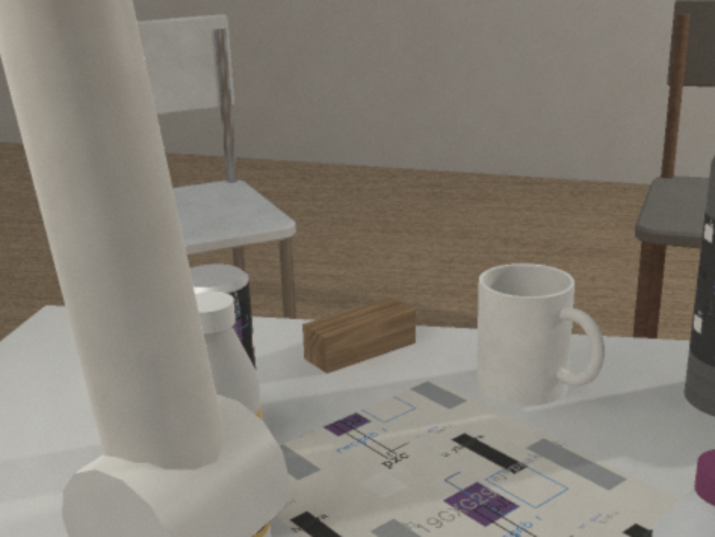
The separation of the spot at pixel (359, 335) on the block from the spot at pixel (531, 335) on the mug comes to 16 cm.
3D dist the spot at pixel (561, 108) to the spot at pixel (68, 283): 362 cm.
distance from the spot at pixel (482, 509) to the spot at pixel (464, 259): 246 cm.
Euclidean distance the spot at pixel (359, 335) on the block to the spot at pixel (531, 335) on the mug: 16 cm.
